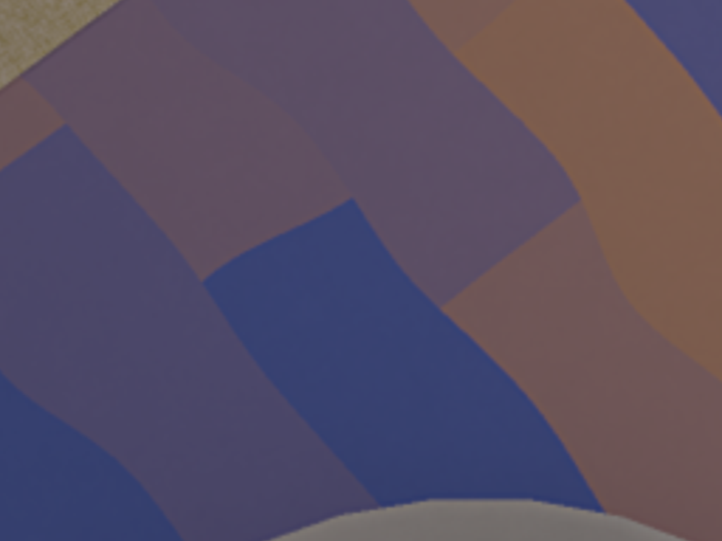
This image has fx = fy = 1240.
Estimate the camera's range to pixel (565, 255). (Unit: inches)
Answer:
9.8 in
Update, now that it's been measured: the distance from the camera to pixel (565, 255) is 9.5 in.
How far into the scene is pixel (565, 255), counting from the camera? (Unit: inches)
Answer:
9.5 in
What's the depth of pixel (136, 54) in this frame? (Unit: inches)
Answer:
10.1 in
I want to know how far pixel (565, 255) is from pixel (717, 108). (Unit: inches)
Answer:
1.7 in
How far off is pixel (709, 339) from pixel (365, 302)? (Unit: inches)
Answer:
2.6 in
